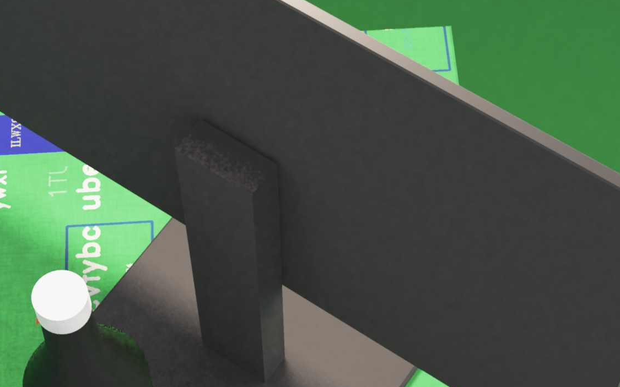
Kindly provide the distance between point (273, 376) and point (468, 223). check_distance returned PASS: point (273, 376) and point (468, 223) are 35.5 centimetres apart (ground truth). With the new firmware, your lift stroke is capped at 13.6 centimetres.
35.5 centimetres

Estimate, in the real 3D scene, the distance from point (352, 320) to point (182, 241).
about 22.1 centimetres

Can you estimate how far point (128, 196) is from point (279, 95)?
about 40.9 centimetres

